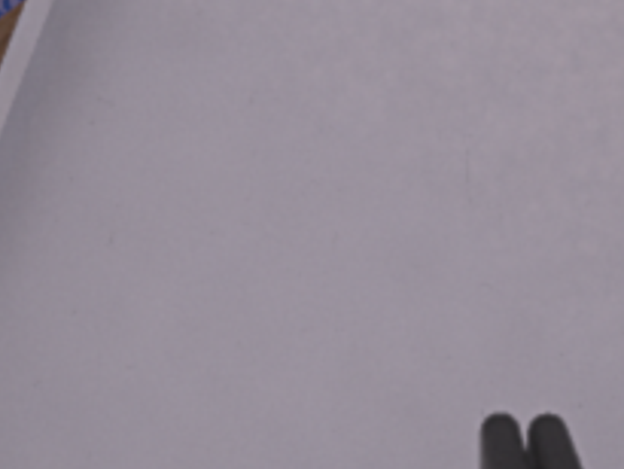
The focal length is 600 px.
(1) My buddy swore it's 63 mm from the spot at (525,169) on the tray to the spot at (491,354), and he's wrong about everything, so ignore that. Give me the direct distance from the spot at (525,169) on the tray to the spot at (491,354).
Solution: about 46 mm
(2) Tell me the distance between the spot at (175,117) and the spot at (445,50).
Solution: about 64 mm
